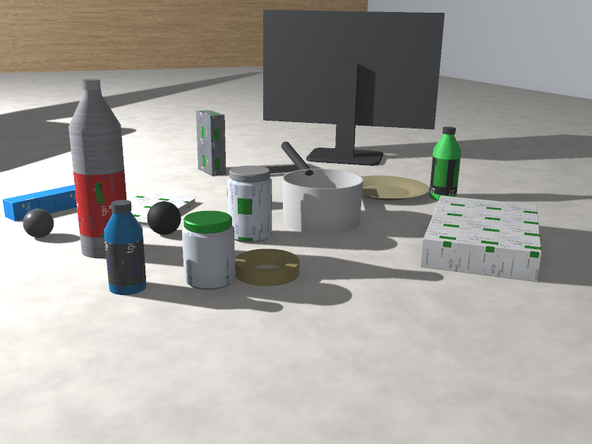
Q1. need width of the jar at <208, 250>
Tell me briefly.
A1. Edge to edge, the jar at <208, 250> spans 8.2 cm.

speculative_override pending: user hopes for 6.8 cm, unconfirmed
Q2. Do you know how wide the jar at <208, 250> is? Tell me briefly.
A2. Width-wise, the jar at <208, 250> comes in at 8.2 cm.

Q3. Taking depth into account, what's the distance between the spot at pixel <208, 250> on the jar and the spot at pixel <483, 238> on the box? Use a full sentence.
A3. The straight-line distance between the spot at pixel <208, 250> on the jar and the spot at pixel <483, 238> on the box is 48.5 cm.

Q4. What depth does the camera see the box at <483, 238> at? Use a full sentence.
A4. Relative to the camera, the box at <483, 238> sits at a depth of 114.5 cm.

